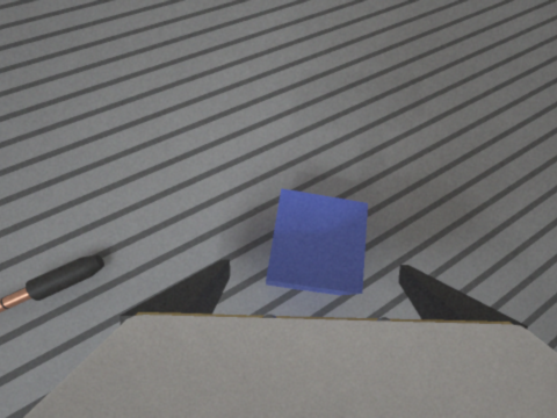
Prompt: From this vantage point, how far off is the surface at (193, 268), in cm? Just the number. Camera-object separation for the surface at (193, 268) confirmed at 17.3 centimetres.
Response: 17.3

